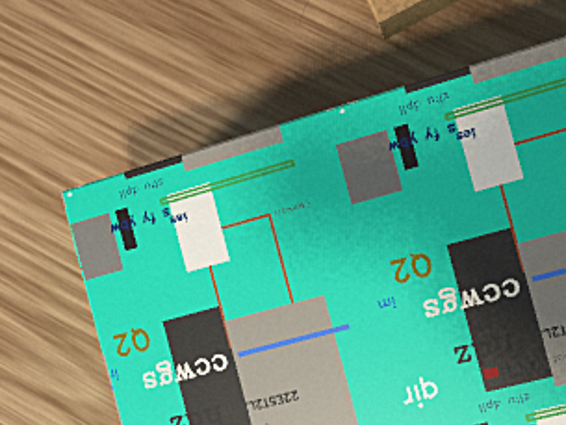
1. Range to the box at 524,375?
229 millimetres
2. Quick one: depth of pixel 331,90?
303 millimetres
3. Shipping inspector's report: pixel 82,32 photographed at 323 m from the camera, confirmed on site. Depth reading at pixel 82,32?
323 m can't be right. It looks like about 323 millimetres.
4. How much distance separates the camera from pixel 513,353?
230 millimetres
